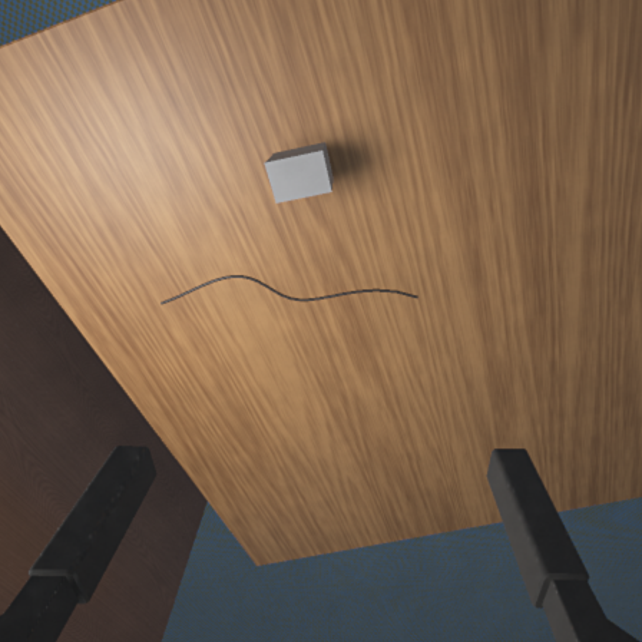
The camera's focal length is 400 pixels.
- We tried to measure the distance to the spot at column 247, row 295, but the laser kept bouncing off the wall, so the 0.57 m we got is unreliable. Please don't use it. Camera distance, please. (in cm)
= 49
